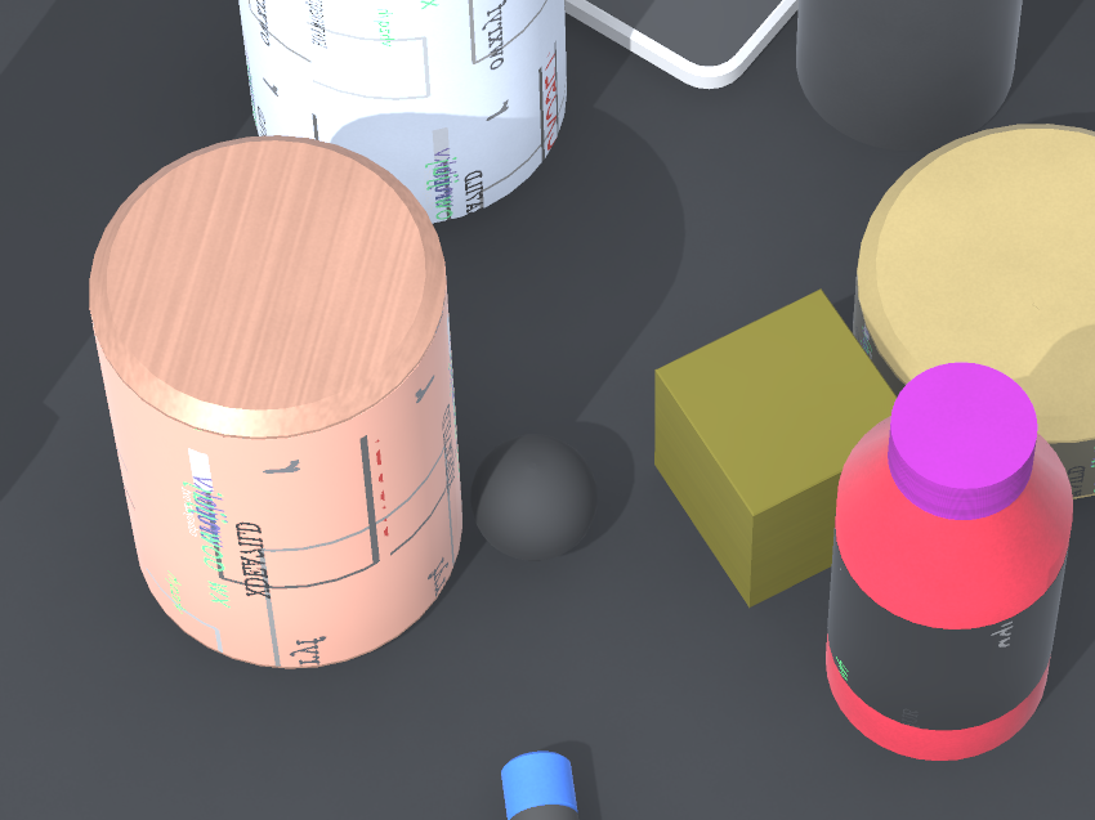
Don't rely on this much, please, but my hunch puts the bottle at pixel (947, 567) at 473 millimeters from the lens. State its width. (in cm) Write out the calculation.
Distance ≈ 98.2 cm
Opposite edges: (832, 550), (1063, 571)
Apparent span = sqrt((1063 - 832)^2 + (571 - 550)^2) = 232 px
Focal length ≈ 4670 px
Actual span = distance * apparent span / focal length = 98.2 * 232 / 4670 = 4.9 cm
